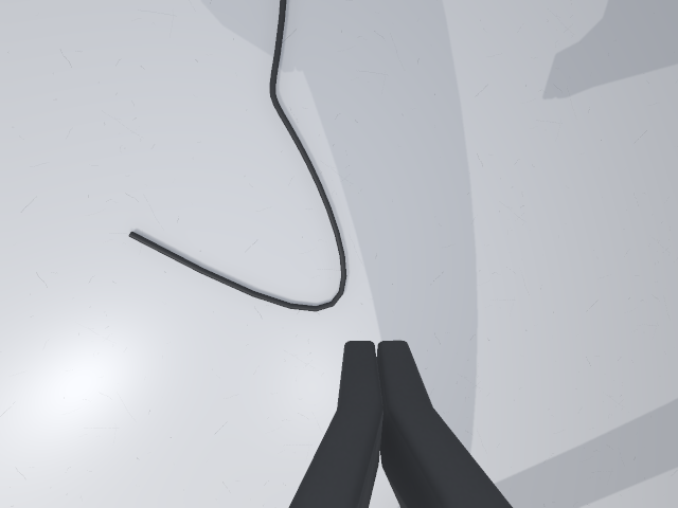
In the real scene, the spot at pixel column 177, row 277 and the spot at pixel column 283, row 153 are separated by 12.9 centimeters, point to point.
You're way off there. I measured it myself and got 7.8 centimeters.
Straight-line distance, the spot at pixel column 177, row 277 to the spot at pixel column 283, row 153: 7.8 centimeters.
